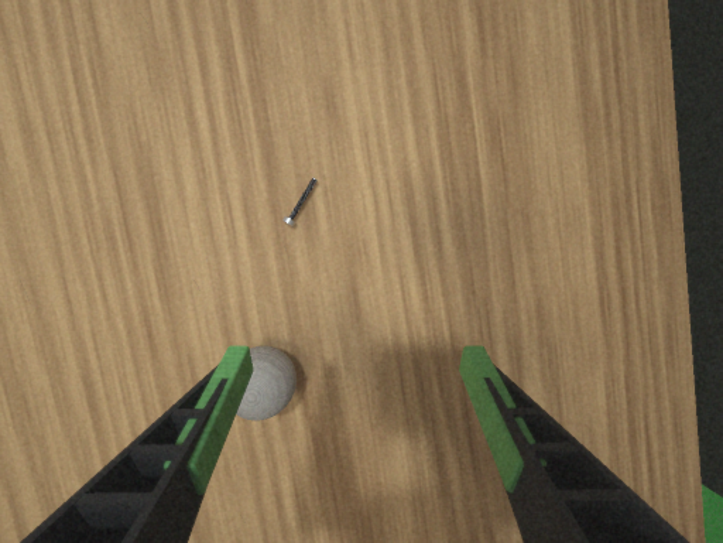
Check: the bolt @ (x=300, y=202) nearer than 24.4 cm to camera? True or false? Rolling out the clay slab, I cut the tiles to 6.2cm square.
true
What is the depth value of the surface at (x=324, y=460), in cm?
20.4 cm
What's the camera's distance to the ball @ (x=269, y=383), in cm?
16.1 cm
